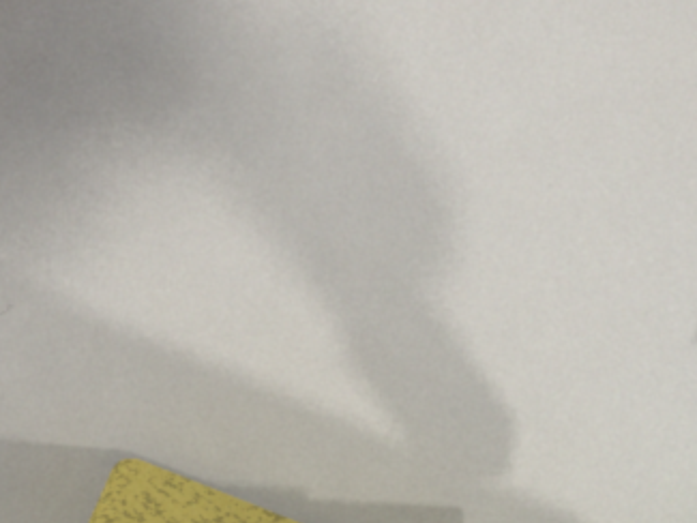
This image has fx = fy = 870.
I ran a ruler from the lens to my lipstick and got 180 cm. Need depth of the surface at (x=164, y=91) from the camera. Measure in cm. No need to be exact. 11
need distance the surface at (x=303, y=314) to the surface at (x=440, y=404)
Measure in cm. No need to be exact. 2
